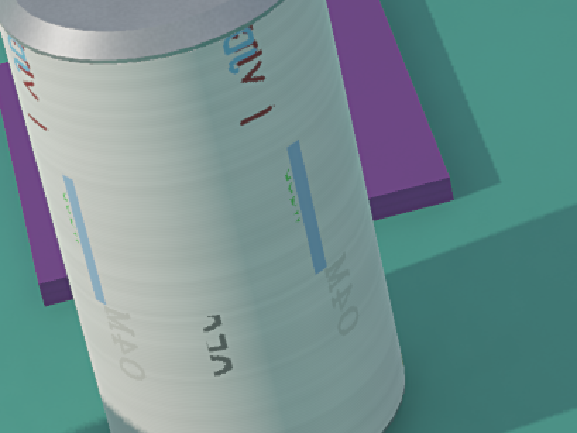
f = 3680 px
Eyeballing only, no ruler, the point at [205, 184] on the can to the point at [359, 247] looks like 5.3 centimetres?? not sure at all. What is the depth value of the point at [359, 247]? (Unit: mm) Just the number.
774

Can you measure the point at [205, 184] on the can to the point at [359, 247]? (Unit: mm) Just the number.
48

